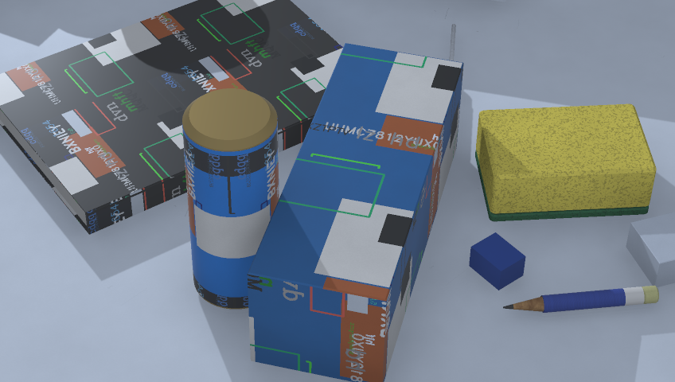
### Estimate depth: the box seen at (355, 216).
34.8in

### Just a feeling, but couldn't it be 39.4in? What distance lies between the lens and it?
34.8in

